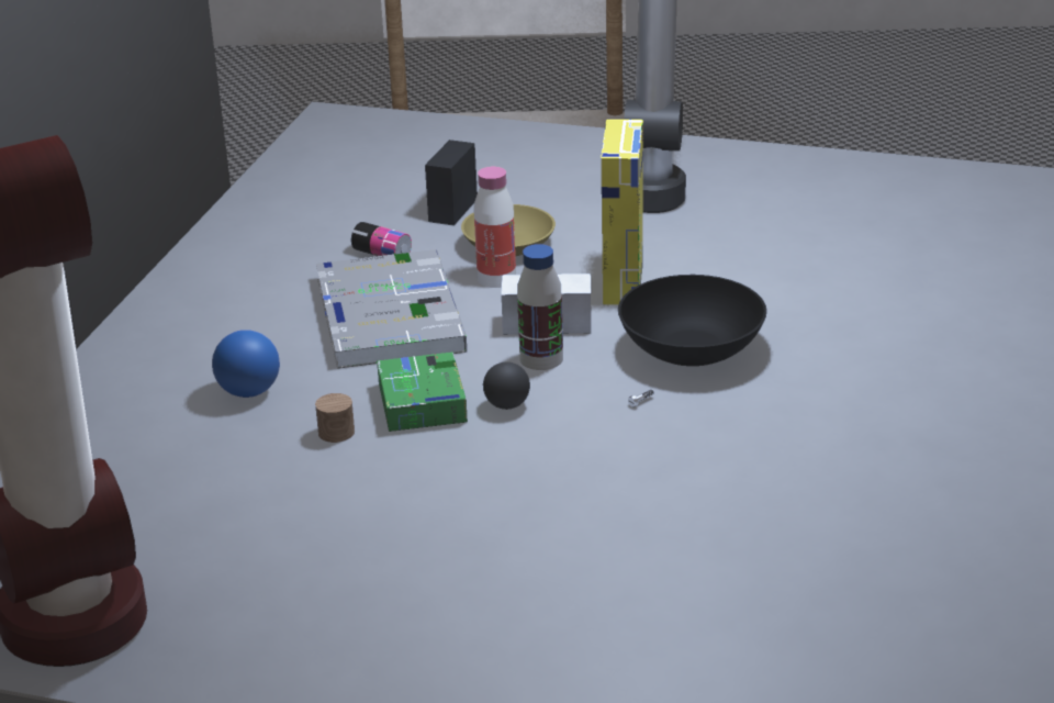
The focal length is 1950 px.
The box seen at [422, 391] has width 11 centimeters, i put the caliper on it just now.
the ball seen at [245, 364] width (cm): 9
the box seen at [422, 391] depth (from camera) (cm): 261
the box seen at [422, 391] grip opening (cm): 11
